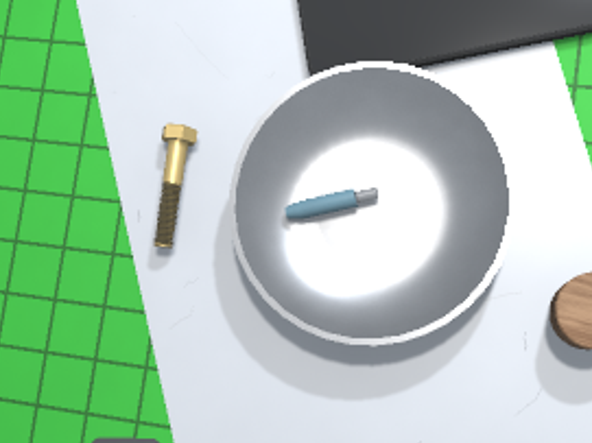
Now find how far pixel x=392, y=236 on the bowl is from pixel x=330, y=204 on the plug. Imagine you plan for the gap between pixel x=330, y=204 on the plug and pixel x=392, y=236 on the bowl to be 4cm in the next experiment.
3.3cm

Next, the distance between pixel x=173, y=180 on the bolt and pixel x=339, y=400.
13.4cm

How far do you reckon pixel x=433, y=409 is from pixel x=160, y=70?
21.8cm

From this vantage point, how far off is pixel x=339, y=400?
37.4cm

